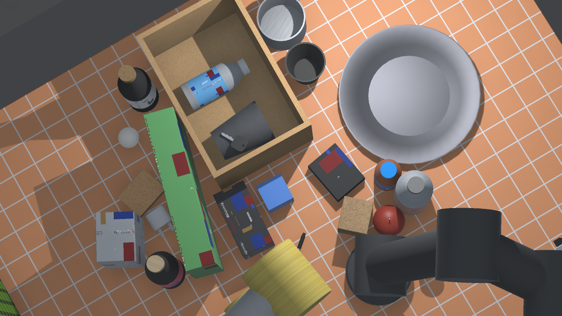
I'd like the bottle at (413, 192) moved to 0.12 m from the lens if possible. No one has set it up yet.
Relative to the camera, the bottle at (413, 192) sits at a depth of 2.74 m.
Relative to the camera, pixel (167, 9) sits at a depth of 3.94 m.
